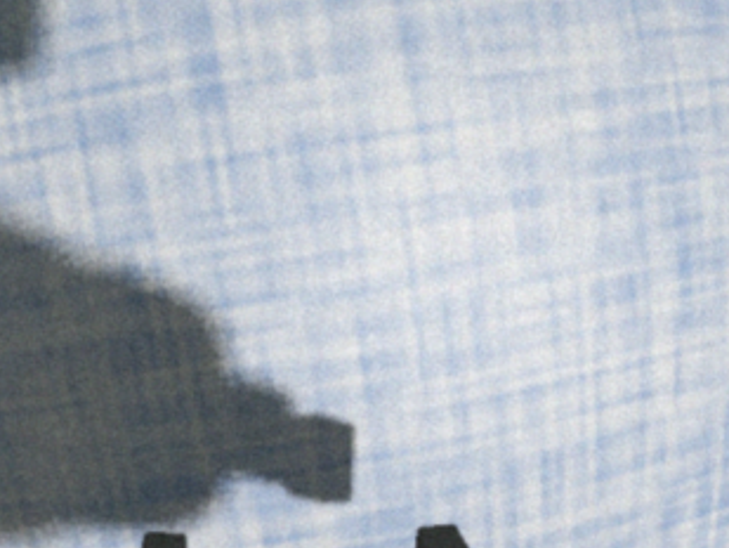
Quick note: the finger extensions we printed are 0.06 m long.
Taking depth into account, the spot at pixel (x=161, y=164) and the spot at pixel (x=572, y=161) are 0.102 m apart.
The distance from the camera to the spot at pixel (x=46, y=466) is 0.168 m.
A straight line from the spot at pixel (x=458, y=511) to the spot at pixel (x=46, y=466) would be 0.11 m long.
